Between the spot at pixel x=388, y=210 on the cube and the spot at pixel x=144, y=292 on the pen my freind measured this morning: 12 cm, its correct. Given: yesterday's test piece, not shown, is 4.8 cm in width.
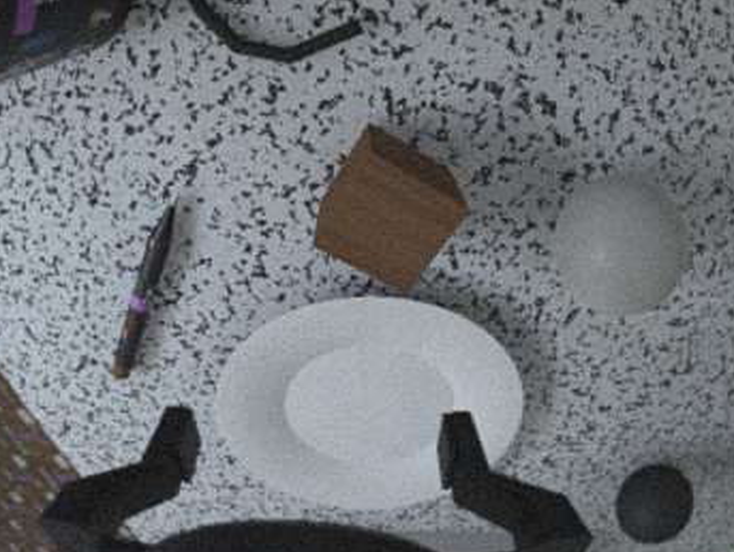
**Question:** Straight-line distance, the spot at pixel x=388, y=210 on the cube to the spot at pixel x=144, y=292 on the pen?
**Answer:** 12 cm

